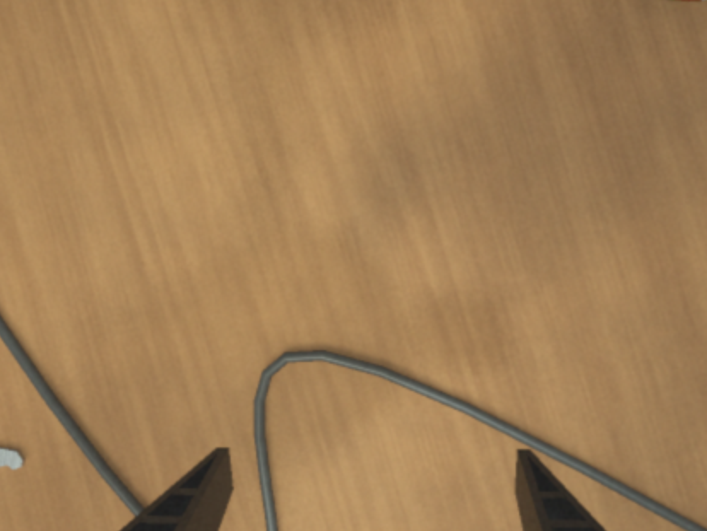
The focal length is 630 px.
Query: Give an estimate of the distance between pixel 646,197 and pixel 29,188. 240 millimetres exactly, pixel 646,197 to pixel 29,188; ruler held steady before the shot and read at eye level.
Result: 240 millimetres
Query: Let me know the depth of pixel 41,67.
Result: around 256 millimetres
